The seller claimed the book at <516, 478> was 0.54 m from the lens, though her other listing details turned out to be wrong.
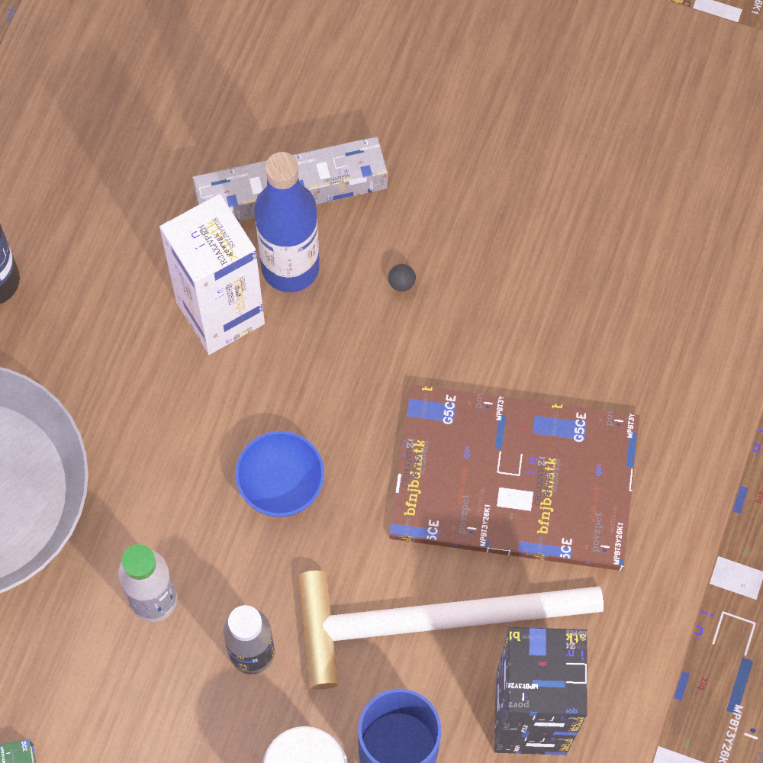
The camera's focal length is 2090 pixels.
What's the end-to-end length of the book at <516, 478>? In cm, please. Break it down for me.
Depth ≈ 205.4 cm
Edges: (401, 461), (631, 493)
Size in the image = sqrt((631 - 401)^2 + (493 - 461)^2) = 232 px
True size = depth * size in the image / focal length = 205.4 * 232 / 2090 = 22.8 cm
